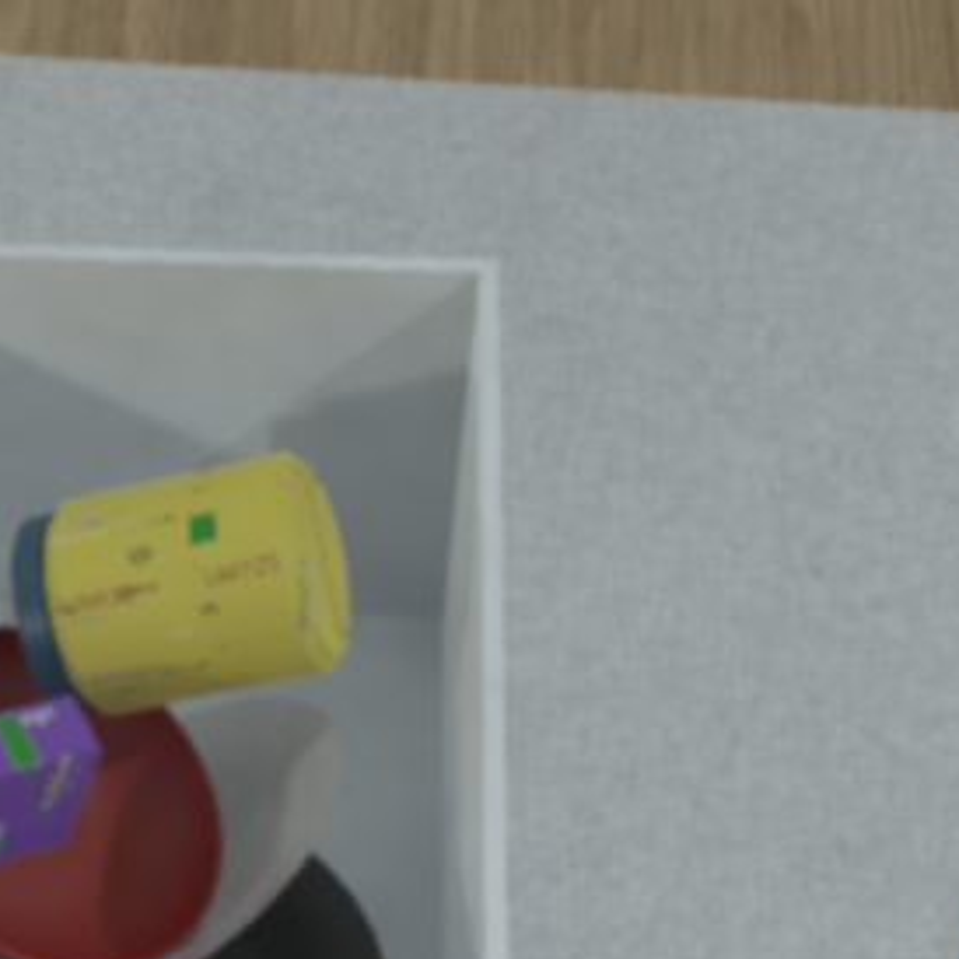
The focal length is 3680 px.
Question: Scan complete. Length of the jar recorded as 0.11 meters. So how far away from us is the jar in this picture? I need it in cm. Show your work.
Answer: Real span = 11.0 cm (from the question)
Edges: (20, 619), (339, 555)
Apparent span = √((339 - 20)² + (619 - 555)²) = 325 px
Depth = focal length × real span / apparent span = 3680 × 11.0 / 325 = 124.6 cm
